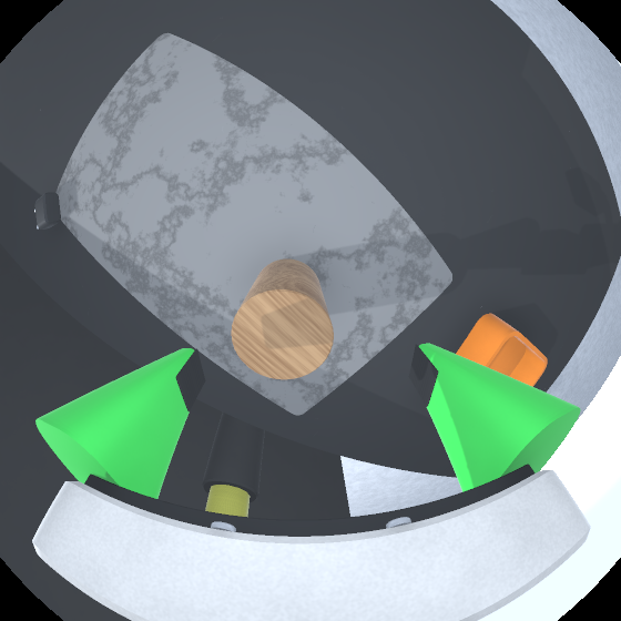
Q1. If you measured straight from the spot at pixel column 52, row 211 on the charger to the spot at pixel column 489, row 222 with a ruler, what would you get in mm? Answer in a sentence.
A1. The Euclidean distance from the spot at pixel column 52, row 211 on the charger to the spot at pixel column 489, row 222 measures 428 mm.

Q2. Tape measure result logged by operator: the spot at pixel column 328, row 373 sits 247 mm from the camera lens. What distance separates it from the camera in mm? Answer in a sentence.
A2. The z-distance from the camera to the spot at pixel column 328, row 373 is 247 mm.

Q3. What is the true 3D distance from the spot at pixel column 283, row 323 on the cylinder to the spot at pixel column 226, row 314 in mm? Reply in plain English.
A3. Straight-line distance, the spot at pixel column 283, row 323 on the cylinder to the spot at pixel column 226, row 314: 106 mm.

